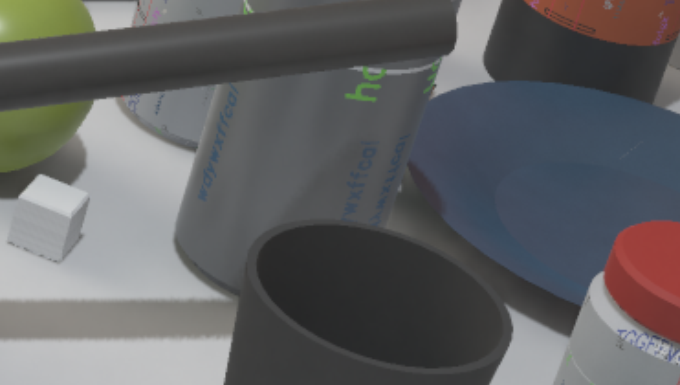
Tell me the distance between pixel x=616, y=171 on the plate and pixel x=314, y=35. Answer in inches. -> 11.9
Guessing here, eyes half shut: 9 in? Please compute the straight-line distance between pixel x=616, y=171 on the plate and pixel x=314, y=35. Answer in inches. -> 11.9
